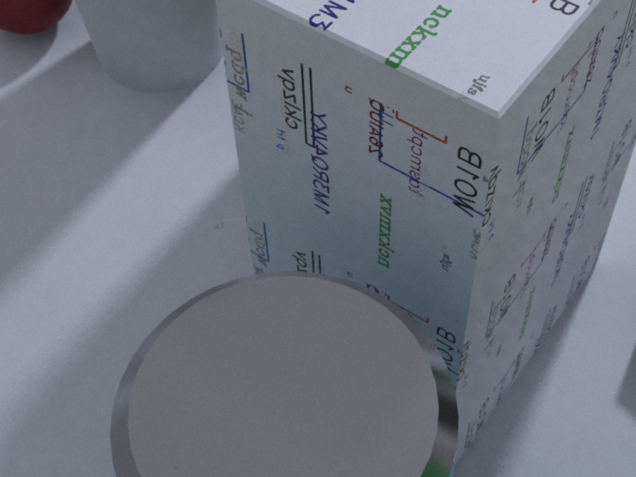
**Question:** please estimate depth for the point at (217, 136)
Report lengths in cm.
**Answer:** ~40 cm

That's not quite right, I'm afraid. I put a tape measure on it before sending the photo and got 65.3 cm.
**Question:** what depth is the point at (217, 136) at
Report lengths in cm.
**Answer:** 65.3 cm

